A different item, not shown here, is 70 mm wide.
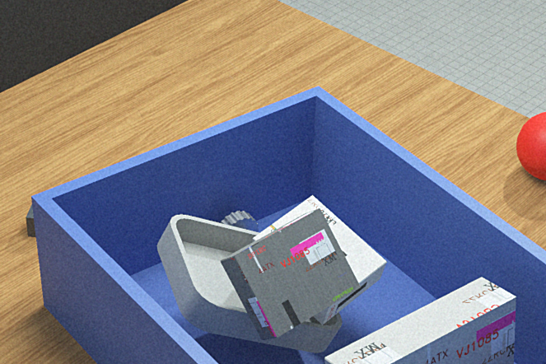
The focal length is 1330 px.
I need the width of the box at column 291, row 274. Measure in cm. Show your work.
Distance from the camera ≈ 103.4 cm
Edges: (242, 302), (340, 247)
Size in pixels = √((340 − 242)² + (302 − 247)²) = 112 px
Real size = distance from the camera × size in pixels ÷ focal length = 103.4 × 112 ÷ 1330 = 8.7 cm
